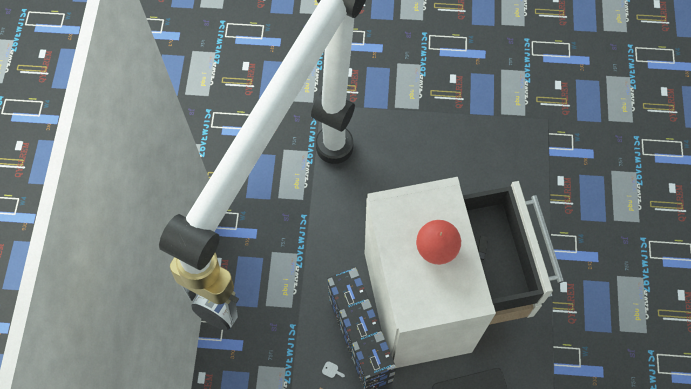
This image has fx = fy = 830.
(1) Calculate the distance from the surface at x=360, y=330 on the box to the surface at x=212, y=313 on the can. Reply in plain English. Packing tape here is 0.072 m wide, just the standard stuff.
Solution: That's roughly 0.27 m.
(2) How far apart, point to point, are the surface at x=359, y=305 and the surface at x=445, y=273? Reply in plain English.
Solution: I get 0.21 m.
